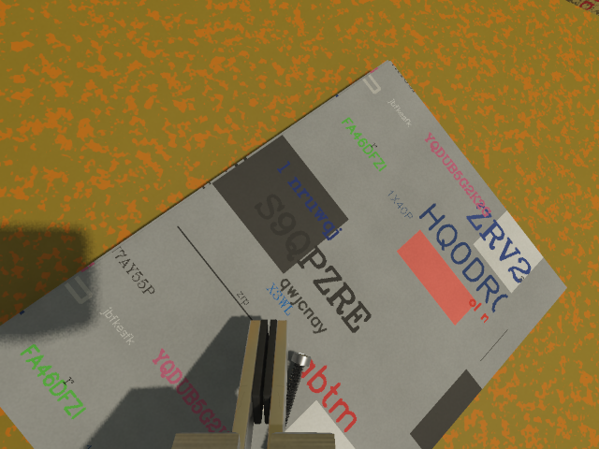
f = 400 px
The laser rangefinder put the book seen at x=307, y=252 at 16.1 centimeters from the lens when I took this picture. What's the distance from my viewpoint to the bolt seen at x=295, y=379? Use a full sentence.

The distance between the lens and the bolt seen at x=295, y=379 is 14.6 centimeters.

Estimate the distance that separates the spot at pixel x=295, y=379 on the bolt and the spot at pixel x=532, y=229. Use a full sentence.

Between the spot at pixel x=295, y=379 on the bolt and the spot at pixel x=532, y=229, the distance is 14.7 centimeters.

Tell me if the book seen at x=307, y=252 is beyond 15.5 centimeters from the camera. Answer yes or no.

Yes

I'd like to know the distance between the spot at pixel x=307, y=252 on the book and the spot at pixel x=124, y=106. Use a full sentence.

The direct distance between the spot at pixel x=307, y=252 on the book and the spot at pixel x=124, y=106 works out to 9.7 centimeters.

